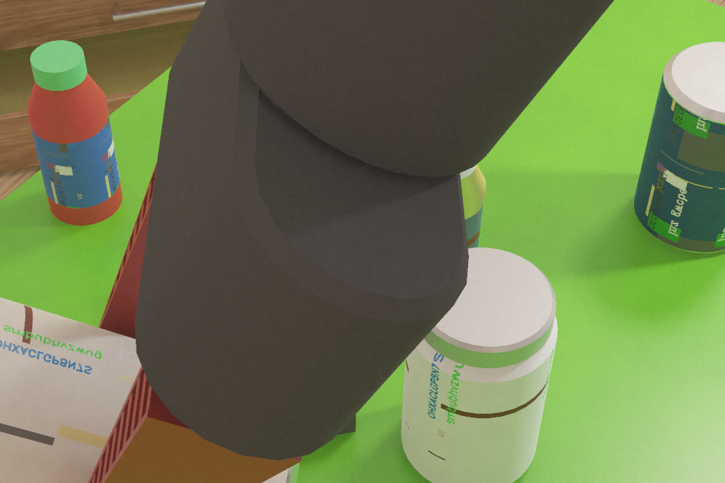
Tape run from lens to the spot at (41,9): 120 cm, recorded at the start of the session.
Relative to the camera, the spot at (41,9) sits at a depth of 120 cm.
